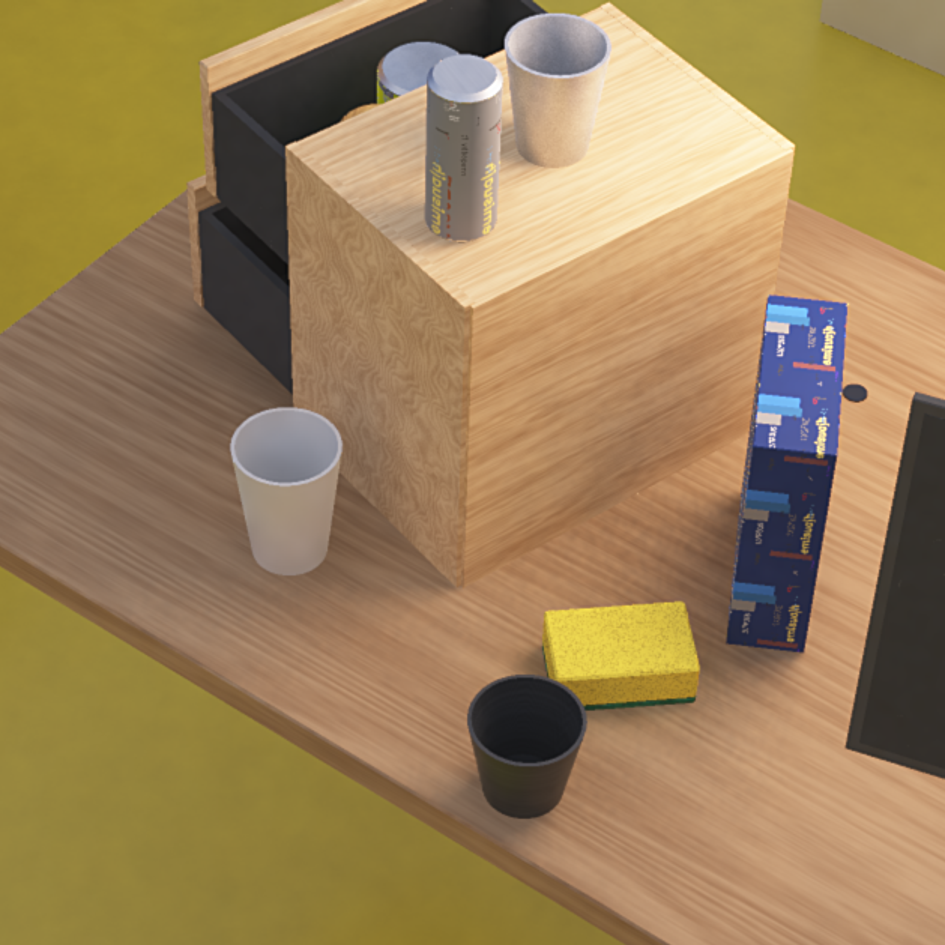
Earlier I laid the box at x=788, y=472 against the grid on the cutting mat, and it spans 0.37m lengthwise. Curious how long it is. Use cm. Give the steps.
Physical size = 37.0 cm, as given
So the length is 37.0 cm.
